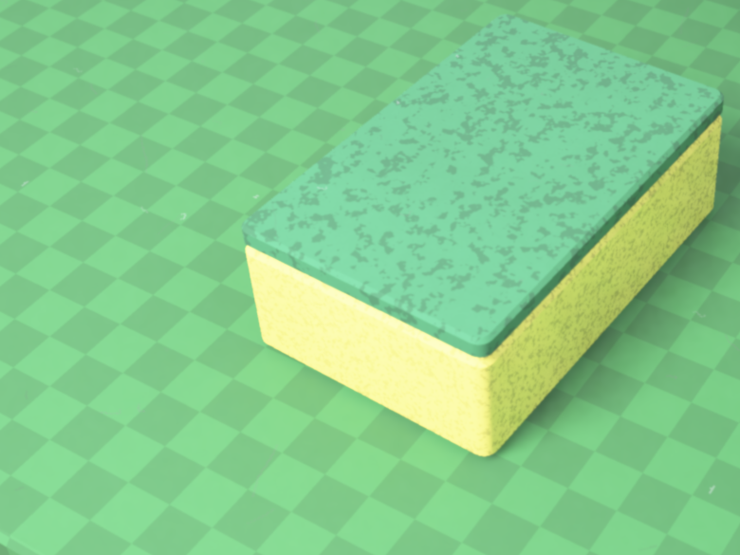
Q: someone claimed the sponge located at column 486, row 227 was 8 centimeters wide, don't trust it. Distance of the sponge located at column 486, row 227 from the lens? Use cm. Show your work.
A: Physical span ≈ 7.7 cm
Edges: (377, 114), (610, 321)
Span in pixels = √((610 - 377)² + (321 - 114)²) = 312 px
Focal length ≈ 1440 px
Distance from the camera = focal length × physical span / span in pixels = 1440 × 7.7 / 312 = 35.5 cm
